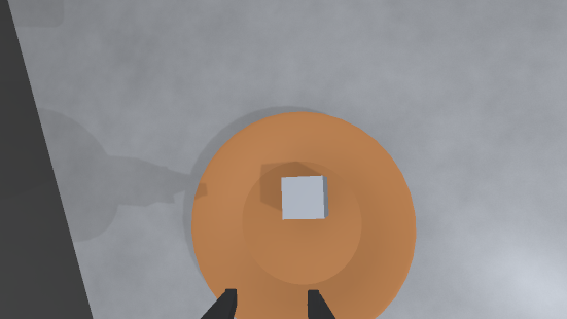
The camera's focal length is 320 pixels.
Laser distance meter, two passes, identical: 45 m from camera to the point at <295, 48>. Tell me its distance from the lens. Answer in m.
Roughly 0.298 m. The 45 m figure must have the wrong number or unit.
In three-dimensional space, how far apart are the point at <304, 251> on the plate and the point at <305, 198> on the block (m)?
0.058 m
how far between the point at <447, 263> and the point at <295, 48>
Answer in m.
0.228 m
